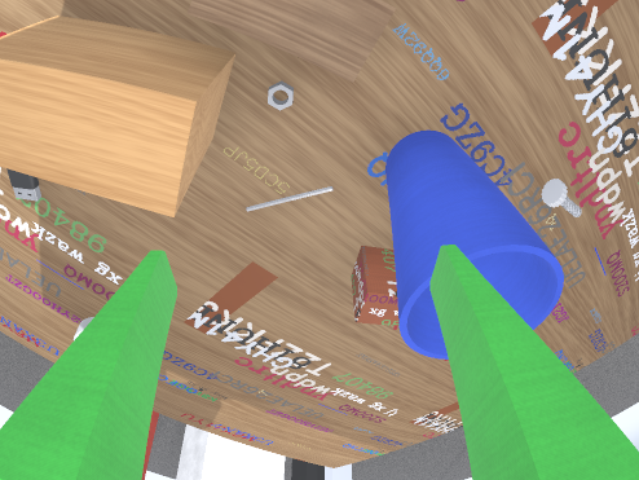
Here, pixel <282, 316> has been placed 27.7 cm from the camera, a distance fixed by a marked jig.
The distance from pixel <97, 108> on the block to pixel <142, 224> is 12.8 cm.
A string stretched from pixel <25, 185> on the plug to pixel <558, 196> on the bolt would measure 32.4 cm.
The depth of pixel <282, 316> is 27.7 cm.
